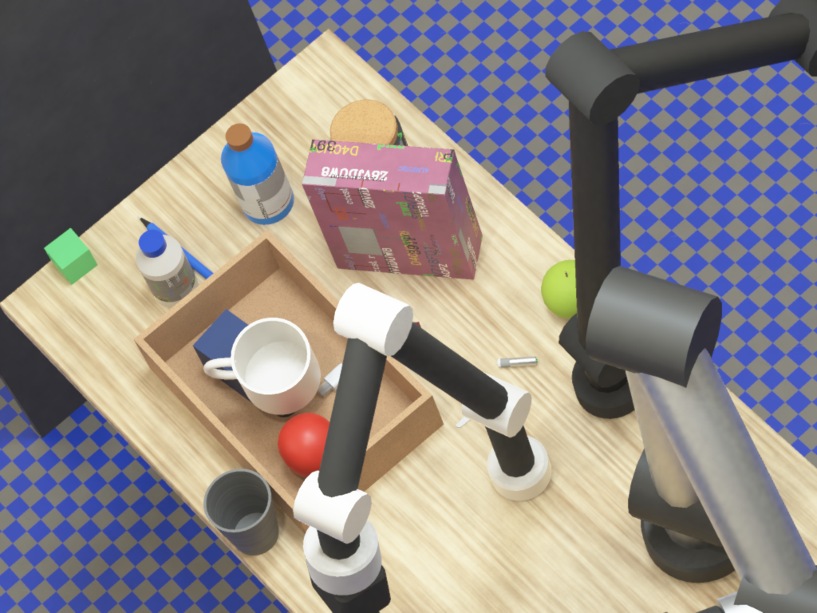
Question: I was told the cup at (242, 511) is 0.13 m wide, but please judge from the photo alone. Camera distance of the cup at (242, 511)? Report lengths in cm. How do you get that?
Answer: Actual span ≈ 9.9 cm
Opposite edges: (215, 478), (276, 539)
Span in pixels = √((276 - 215)² + (539 - 478)²) = 86 px
Focal length ≈ 3120 px
Distance from the camera = focal length · actual span / span in pixels = 3120 · 9.9 / 86 = 359.2 cm
